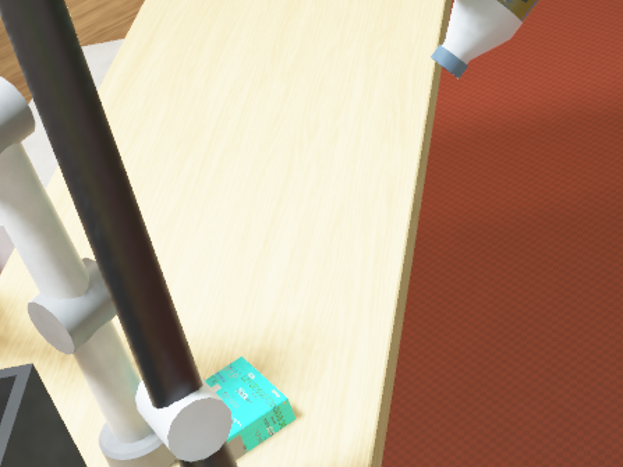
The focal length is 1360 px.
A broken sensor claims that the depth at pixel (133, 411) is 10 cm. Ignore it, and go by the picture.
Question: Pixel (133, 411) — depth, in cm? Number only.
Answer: 125.2

